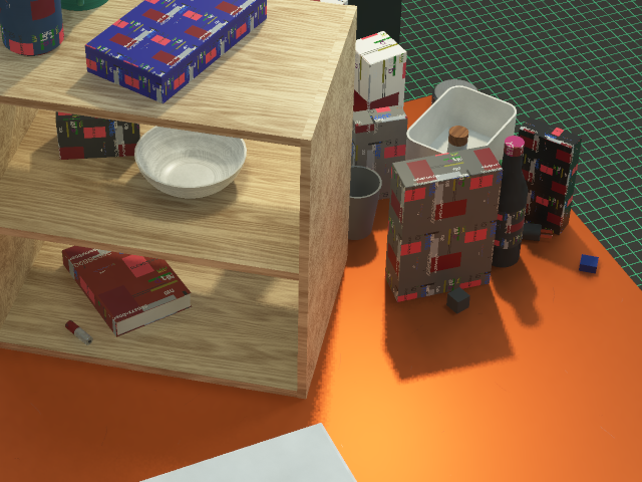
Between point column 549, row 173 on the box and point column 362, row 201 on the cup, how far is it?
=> ~0.3 meters
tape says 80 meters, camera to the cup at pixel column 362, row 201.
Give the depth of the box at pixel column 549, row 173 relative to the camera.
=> Roughly 2.6 meters.
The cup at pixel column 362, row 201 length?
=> I make the cup at pixel column 362, row 201 about 0.1 meters.
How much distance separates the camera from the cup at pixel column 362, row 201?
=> About 2.6 meters, going by the photo. Is 80 meters a typo?
